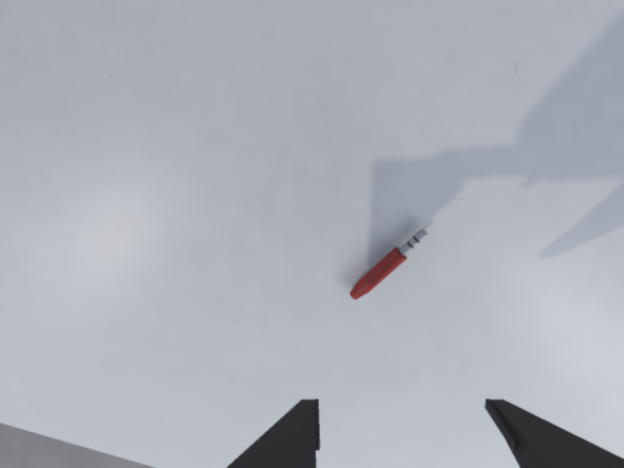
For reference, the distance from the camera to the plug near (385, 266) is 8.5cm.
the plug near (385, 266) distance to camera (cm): 8.5
